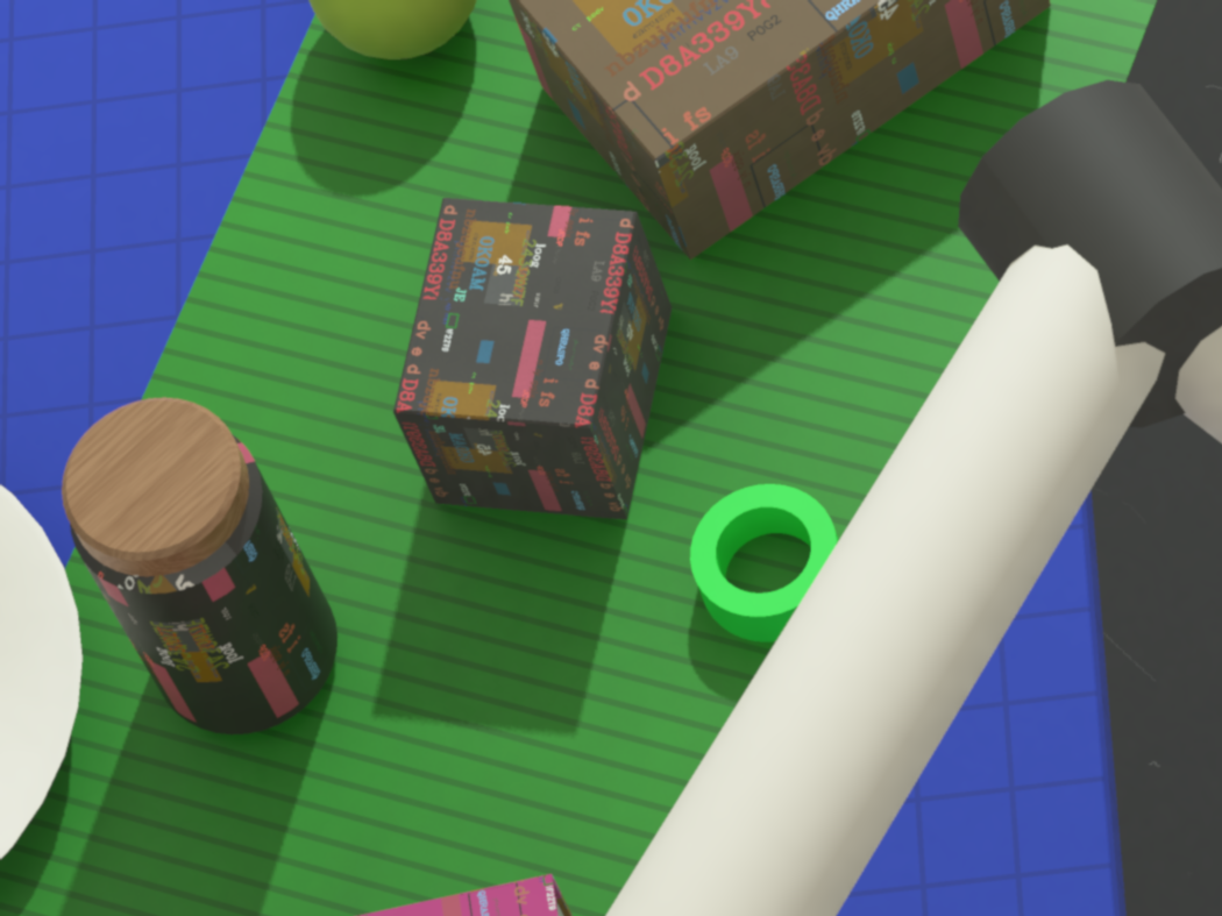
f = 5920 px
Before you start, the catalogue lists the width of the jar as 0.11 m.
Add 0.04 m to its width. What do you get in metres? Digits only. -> 0.15
